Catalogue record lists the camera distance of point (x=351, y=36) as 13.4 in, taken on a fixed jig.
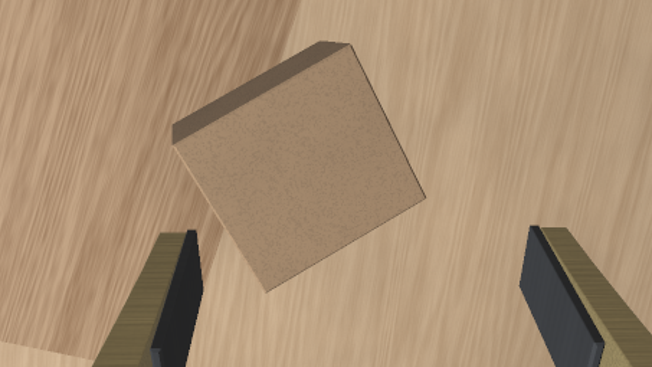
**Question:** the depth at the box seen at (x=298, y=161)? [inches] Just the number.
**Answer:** 11.1

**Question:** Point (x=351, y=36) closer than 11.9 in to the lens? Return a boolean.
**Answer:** false

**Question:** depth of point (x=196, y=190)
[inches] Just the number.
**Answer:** 13.3

